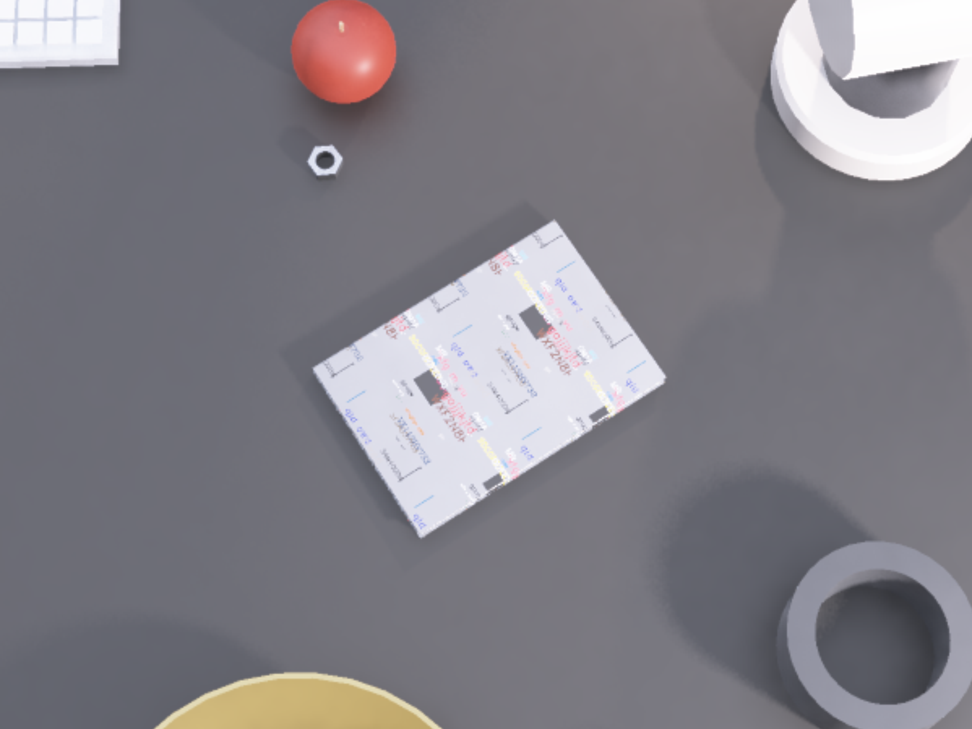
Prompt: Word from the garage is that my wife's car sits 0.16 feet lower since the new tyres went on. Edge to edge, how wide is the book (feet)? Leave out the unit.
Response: 0.4

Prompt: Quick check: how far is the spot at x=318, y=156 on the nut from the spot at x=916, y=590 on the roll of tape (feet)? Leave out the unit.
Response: 1.5

